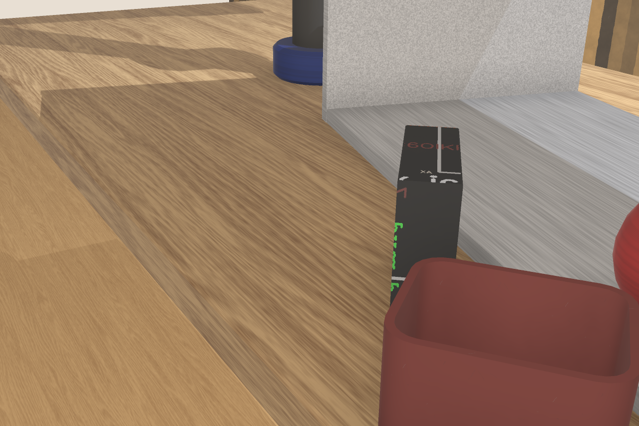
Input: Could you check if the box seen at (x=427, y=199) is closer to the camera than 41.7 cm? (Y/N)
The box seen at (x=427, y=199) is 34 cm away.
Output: Y
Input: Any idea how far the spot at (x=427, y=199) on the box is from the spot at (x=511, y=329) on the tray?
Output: about 6.7 cm
